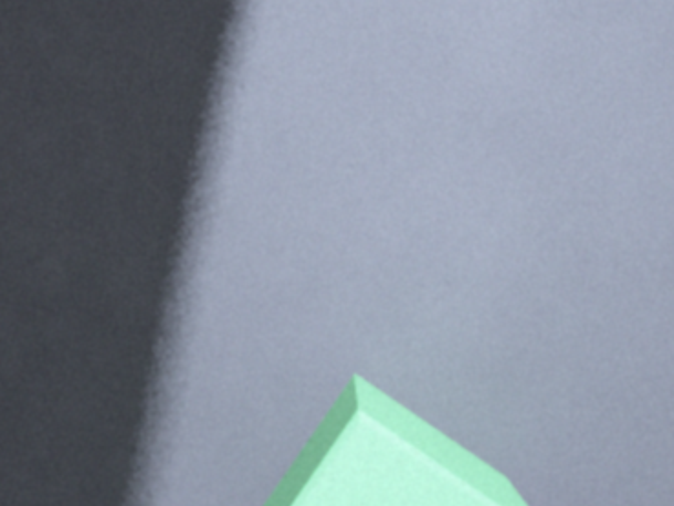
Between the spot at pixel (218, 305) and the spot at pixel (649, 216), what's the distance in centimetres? ~10.1 cm
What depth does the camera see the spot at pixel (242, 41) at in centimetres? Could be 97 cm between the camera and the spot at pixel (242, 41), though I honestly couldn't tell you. ~17.1 cm
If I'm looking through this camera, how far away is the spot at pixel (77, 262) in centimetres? ~17.1 cm
